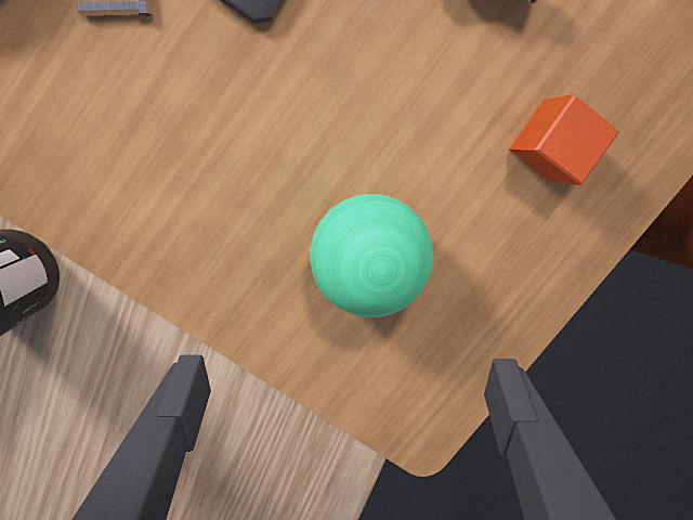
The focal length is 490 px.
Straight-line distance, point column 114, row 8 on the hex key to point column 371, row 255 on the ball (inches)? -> 7.2
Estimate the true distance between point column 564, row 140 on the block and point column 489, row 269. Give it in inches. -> 3.5
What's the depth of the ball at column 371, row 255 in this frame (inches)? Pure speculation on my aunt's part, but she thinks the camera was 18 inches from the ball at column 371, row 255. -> 9.2
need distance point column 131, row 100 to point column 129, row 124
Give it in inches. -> 0.5
